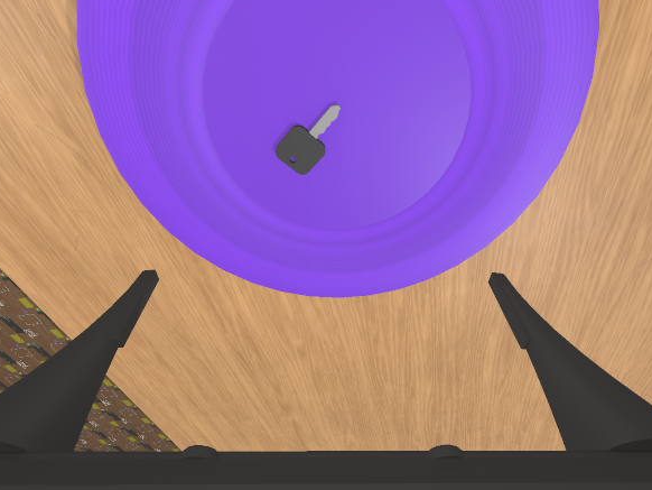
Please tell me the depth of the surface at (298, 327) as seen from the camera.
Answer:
309 mm.
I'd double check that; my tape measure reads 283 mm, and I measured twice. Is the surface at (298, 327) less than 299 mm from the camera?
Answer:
Yes.
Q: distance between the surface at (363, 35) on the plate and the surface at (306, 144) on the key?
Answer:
57 mm.
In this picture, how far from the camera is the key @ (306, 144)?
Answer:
183 mm.
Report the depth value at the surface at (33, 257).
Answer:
242 mm.
